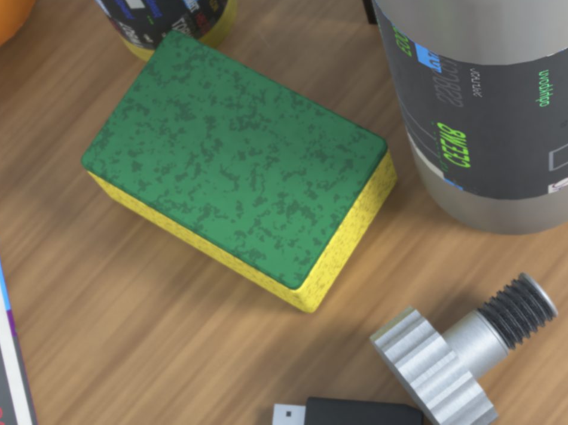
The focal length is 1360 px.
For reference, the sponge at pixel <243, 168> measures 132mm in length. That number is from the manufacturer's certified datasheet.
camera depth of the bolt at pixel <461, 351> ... 582mm.
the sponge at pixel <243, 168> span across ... 89mm.
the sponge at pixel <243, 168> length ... 132mm.
